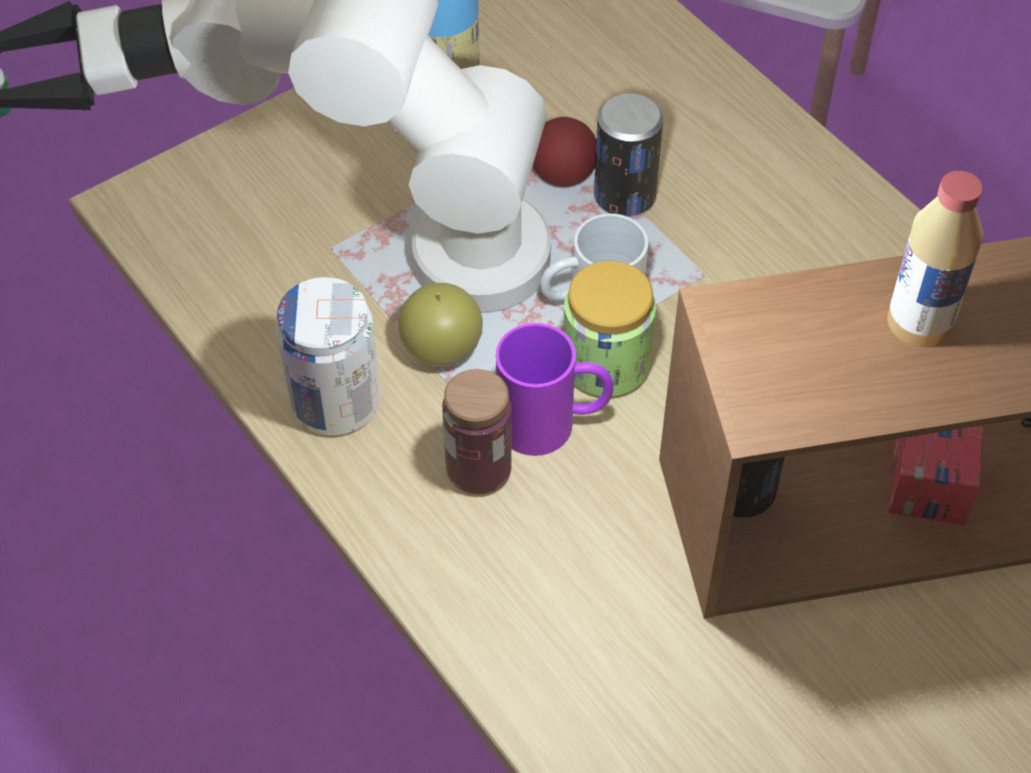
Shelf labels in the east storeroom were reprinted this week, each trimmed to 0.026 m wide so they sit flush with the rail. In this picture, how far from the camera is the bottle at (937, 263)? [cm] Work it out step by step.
Real span ≈ 5.2 cm
Edge pixels: (906, 247), (972, 269)
Span in pixels = √((972 − 906)² + (269 − 247)²) = 70 px
Focal length ≈ 1730 px
Distance from the camera = focal length × real span ÷ span in pixels = 1730 × 5.2 ÷ 70 = 128.5 cm
